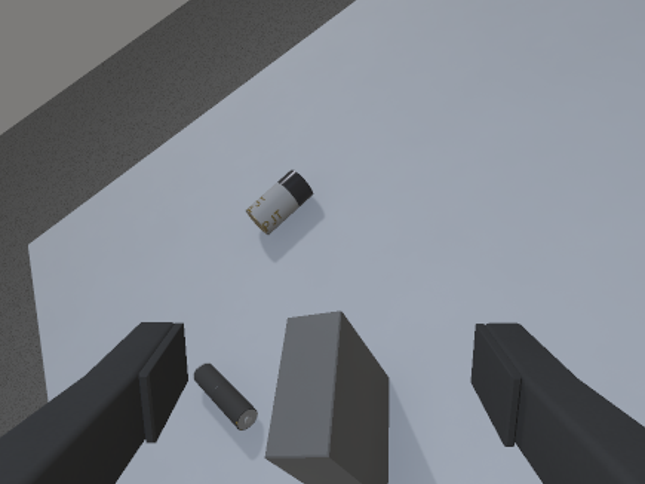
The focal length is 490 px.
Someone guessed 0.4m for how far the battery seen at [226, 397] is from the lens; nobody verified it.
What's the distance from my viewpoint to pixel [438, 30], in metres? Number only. 0.597
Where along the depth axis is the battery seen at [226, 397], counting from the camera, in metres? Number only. 0.364
